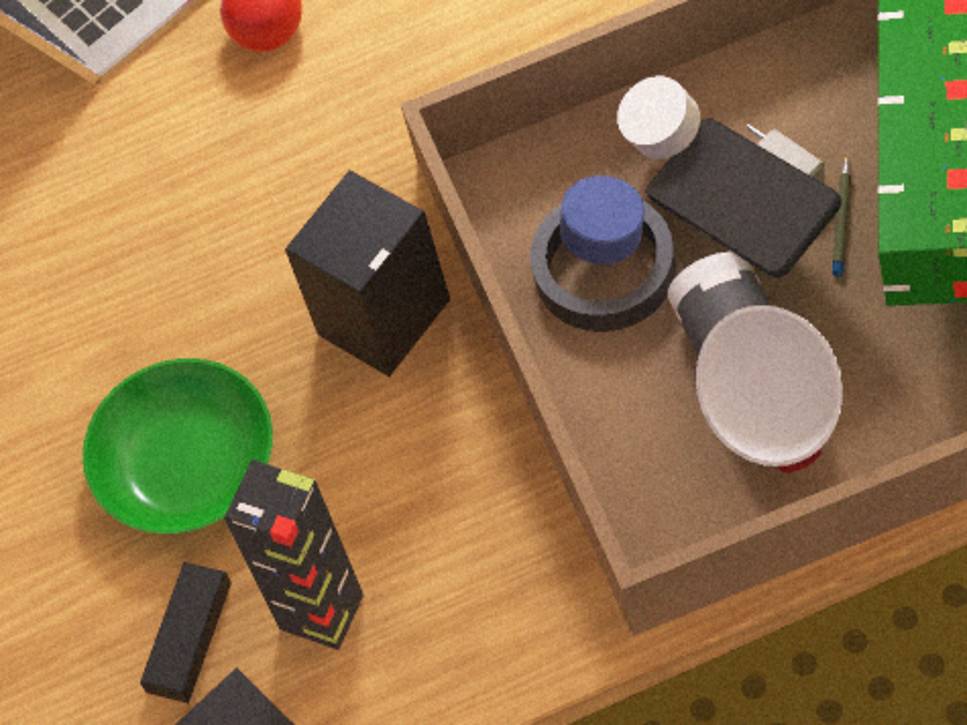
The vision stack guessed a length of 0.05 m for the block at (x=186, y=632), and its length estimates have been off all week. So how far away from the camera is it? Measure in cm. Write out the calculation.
Actual size ≈ 9.0 cm
Endpoints: (163, 694), (208, 568)
Apparent size = √((208 - 163)² + (694 - 568)²) = 134 px
Focal length ≈ 2910 px
Distance from the camera = focal length · actual size / apparent size = 2910 · 9.0 / 134 = 195.4 cm
